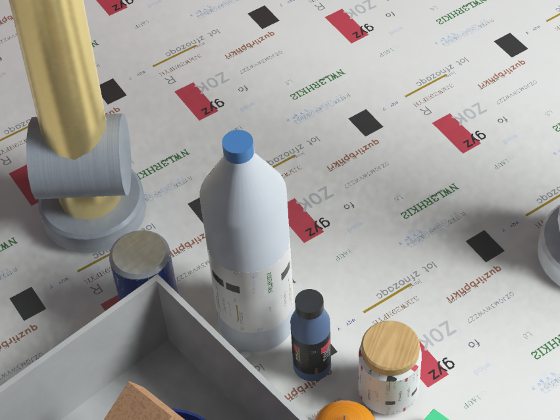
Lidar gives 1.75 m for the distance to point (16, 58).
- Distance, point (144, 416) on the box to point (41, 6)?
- Around 0.42 m.
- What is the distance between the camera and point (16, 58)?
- 1.75 m.
